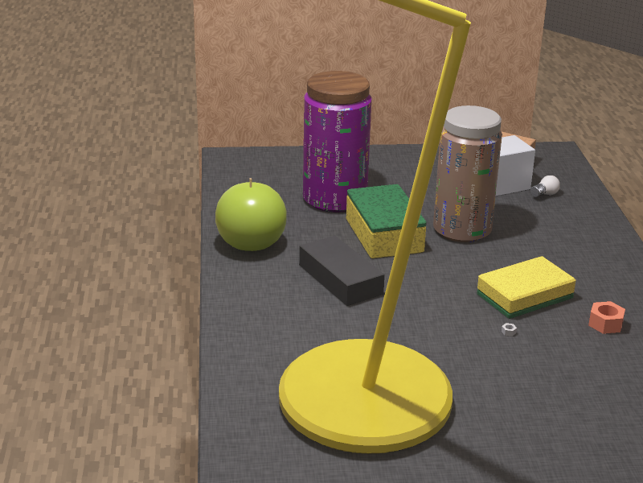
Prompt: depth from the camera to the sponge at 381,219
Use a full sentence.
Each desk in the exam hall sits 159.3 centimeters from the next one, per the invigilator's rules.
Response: Relative to the camera, the sponge at 381,219 sits at a depth of 125.5 centimeters.

